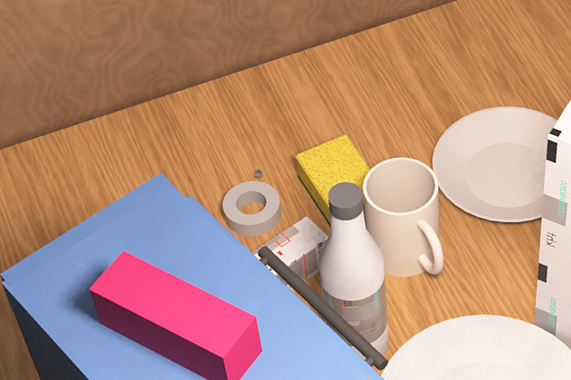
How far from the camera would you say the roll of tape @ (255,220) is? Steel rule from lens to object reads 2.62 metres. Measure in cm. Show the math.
Depth ≈ 262.0 cm (from the question)
No estimate is needed, so the answer is 262.0 cm.
